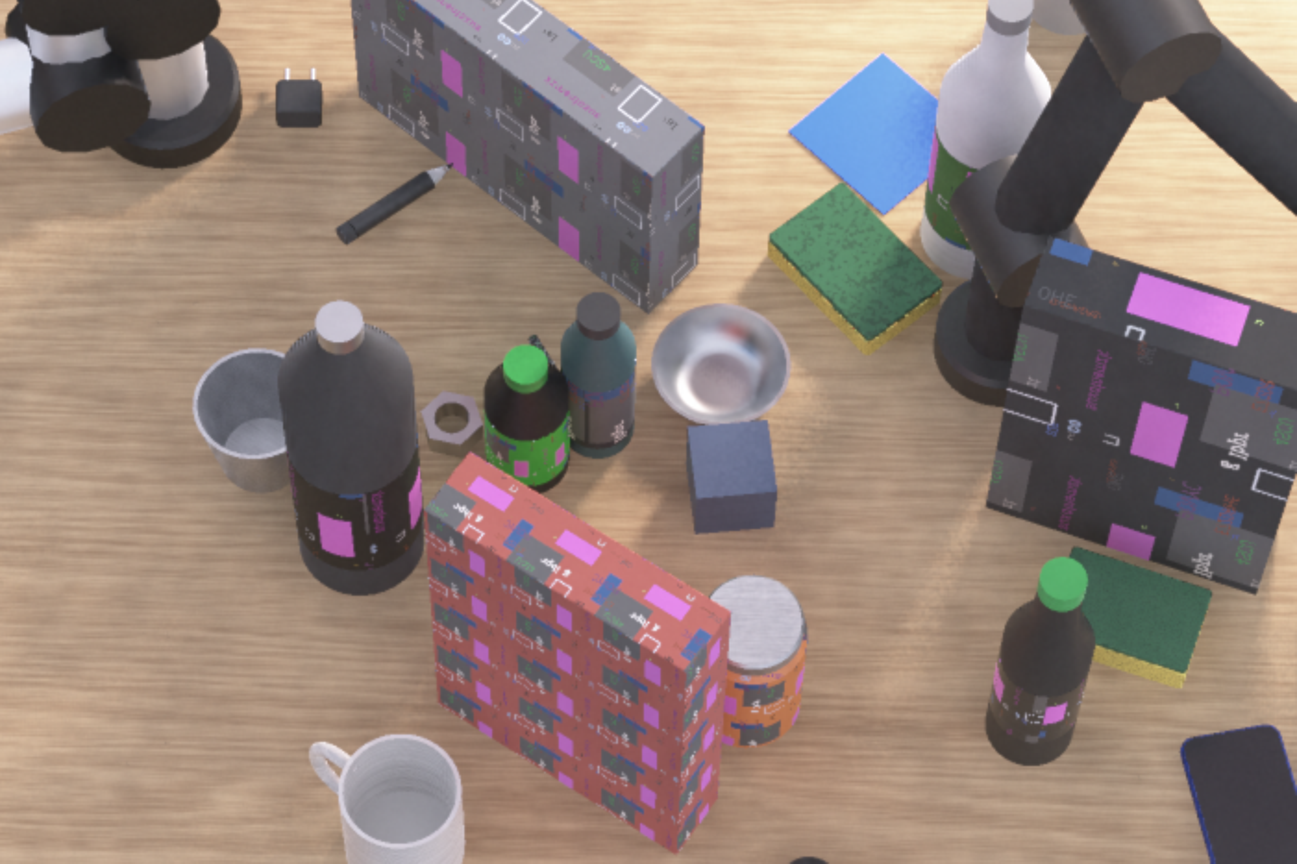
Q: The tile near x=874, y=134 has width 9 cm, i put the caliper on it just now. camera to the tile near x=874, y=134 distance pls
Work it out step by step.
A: Actual size ≈ 9.0 cm, as given
Edge pixels: (836, 92), (928, 173)
Size in the image = √((928 − 836)² + (173 − 92)²) = 123 px
Focal length ≈ 4200 px
Depth = focal length × actual size / size in the image = 4200 × 9.0 / 123 = 307.3 cm
